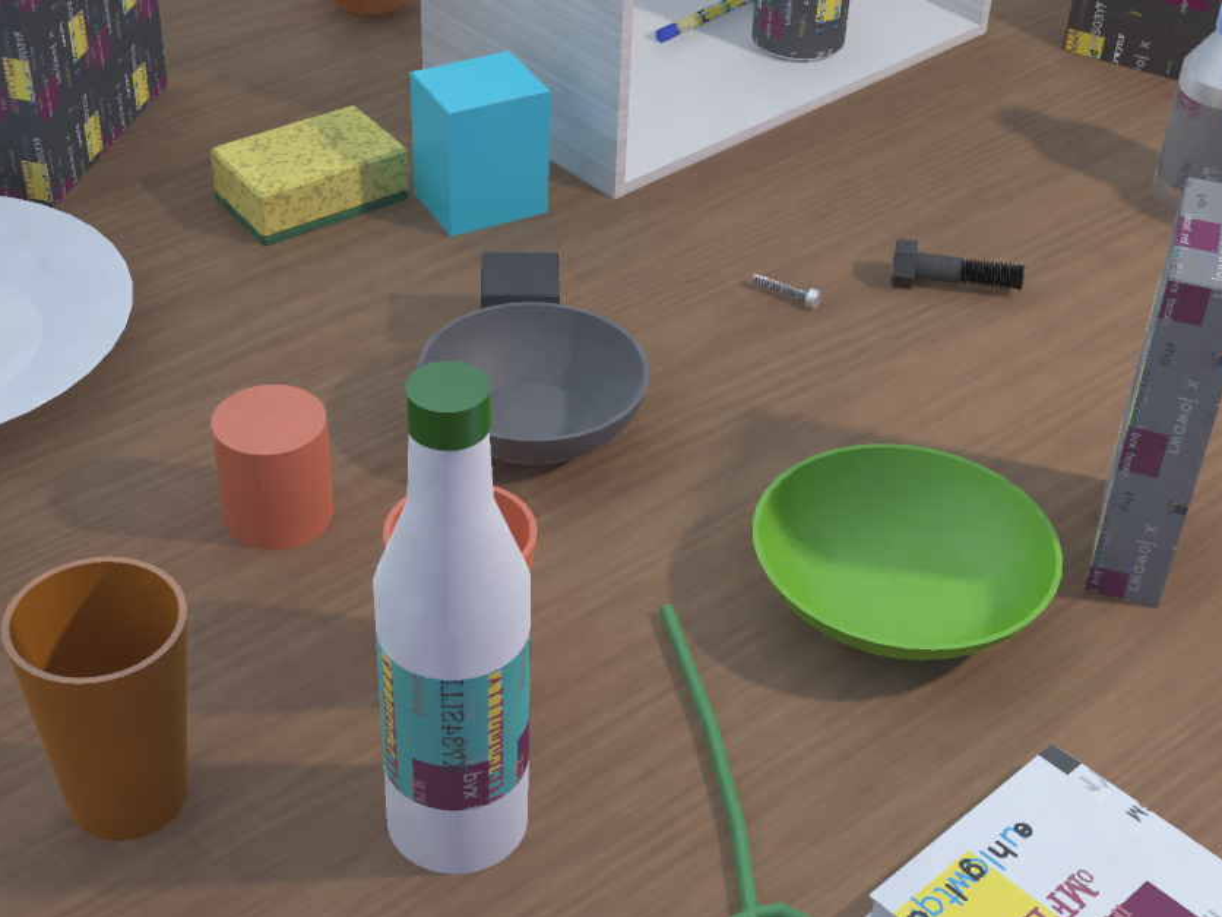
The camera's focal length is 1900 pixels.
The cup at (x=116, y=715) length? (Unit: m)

0.118 m

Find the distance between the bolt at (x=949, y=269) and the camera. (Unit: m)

1.121 m

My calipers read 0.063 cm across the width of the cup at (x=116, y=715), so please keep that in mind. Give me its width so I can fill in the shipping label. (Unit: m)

0.063 cm can't be right. It looks like about 0.063 m.

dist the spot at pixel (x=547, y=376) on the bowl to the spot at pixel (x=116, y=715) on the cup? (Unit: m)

0.376 m

